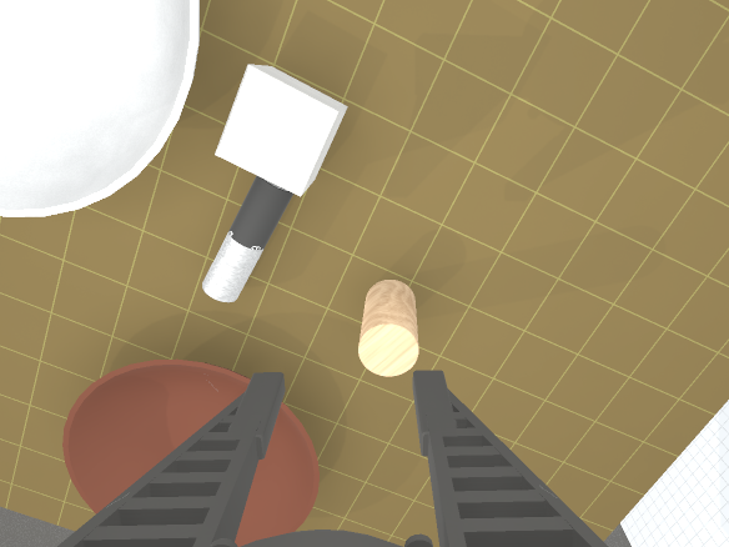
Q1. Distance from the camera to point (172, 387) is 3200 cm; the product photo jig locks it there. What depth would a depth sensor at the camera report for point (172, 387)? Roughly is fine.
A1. That 3200 cm doesn't fit this picture. I'd estimate 28 cm.

